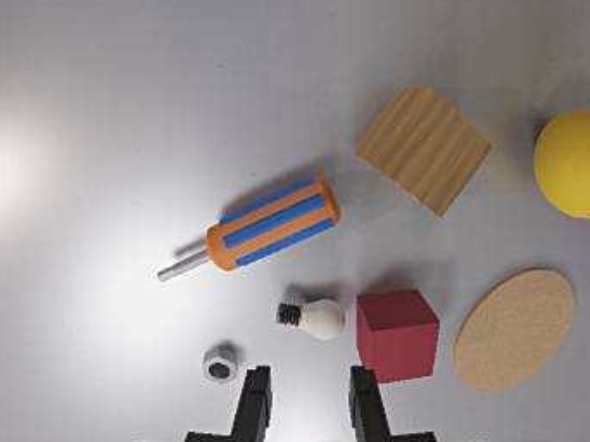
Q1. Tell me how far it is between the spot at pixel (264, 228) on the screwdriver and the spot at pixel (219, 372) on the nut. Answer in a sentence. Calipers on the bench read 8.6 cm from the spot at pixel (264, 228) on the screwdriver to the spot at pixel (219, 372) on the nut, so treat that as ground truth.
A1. It comes to 8.6 cm.

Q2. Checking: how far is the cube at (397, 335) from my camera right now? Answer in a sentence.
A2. That's 13.5 cm.

